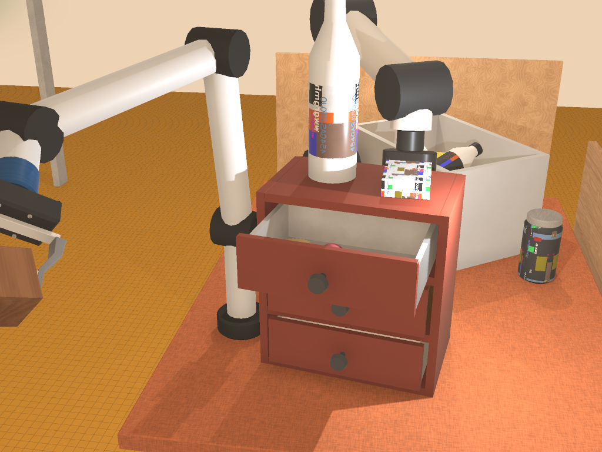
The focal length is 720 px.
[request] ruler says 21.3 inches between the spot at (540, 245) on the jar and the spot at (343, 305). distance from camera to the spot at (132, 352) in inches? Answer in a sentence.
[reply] Measured from the camera, the spot at (132, 352) is 92.8 inches away.
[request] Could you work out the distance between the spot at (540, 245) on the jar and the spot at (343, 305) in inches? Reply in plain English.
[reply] Straight-line distance, the spot at (540, 245) on the jar to the spot at (343, 305): 21.3 inches.
